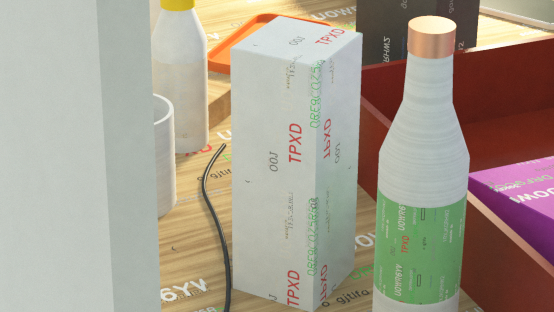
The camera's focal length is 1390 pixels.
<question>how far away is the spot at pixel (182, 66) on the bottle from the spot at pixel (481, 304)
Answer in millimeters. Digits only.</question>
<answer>344</answer>
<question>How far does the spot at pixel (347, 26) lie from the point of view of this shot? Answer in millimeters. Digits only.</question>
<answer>1487</answer>
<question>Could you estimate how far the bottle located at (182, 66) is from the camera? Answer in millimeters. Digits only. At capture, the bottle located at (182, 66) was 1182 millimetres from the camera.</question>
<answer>1182</answer>
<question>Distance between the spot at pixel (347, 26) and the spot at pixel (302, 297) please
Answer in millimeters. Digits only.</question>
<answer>550</answer>
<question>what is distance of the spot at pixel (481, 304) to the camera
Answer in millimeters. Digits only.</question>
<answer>1002</answer>
